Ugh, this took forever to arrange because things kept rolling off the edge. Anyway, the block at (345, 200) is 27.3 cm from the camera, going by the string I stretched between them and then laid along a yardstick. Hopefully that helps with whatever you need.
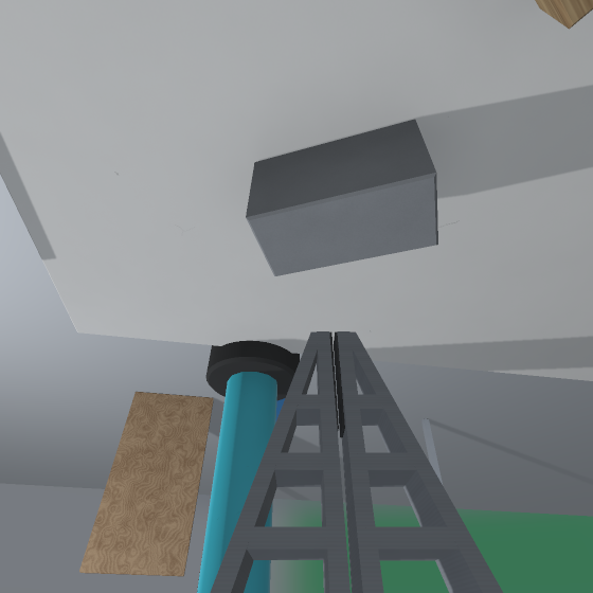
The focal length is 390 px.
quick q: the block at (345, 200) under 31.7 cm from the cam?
yes

